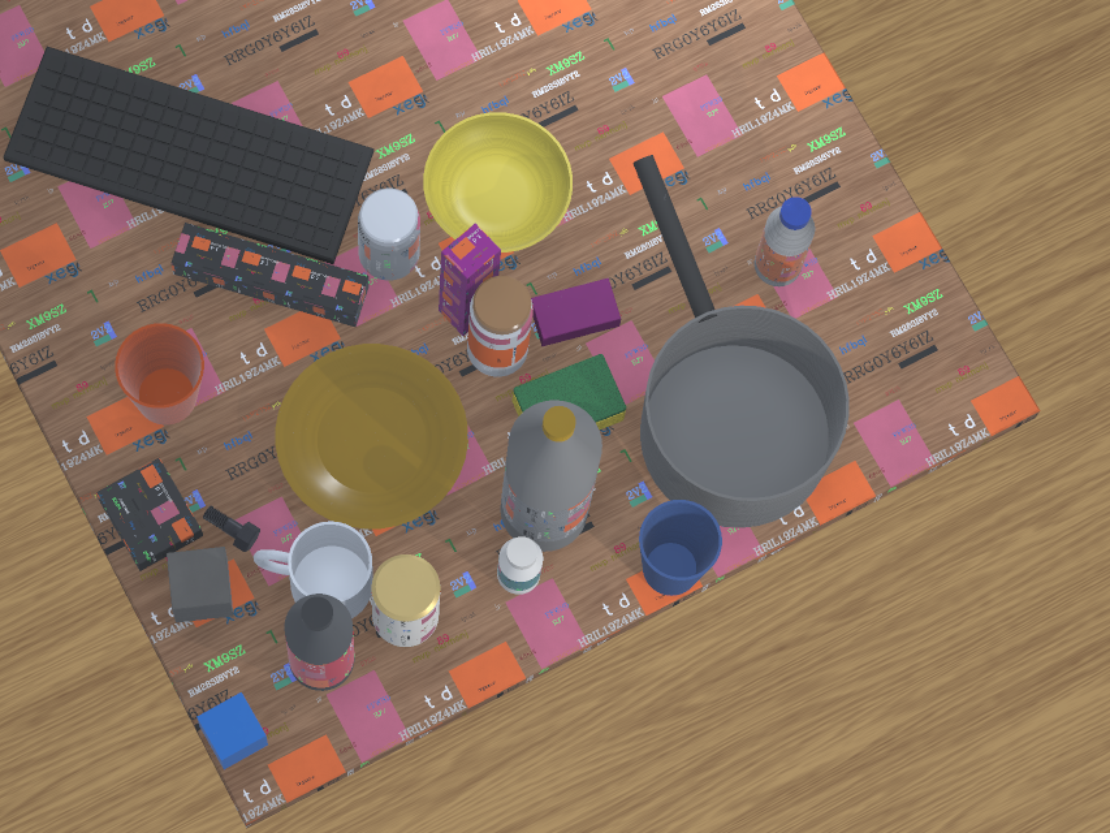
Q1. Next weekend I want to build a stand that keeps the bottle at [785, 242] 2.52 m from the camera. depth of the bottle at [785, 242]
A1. 3.22 m

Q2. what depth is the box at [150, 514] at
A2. 3.22 m

